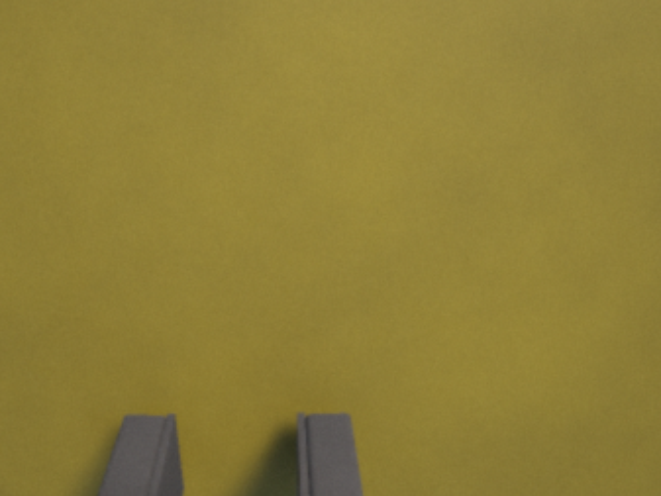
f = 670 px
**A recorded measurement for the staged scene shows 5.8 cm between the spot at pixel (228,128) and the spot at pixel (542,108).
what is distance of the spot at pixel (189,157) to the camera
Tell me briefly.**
The distance from the camera to the spot at pixel (189,157) is 11.8 cm.

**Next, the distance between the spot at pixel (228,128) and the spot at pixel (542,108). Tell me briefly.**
From the spot at pixel (228,128) to the spot at pixel (542,108) it is 5.8 cm.

